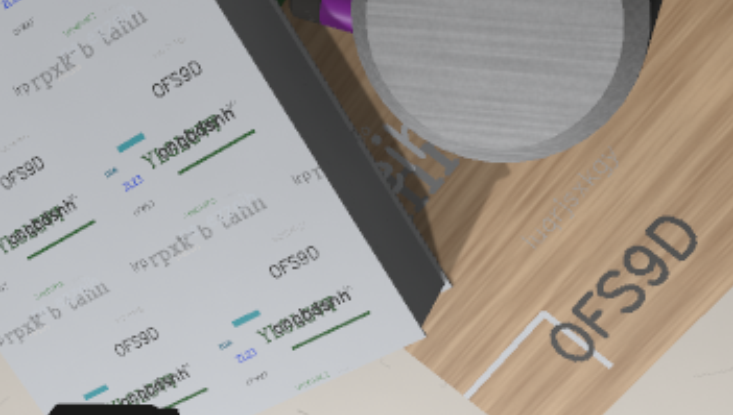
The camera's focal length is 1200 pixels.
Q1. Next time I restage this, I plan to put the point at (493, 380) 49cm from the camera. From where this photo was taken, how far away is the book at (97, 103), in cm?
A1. 34.9cm

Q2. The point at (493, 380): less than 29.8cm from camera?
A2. no

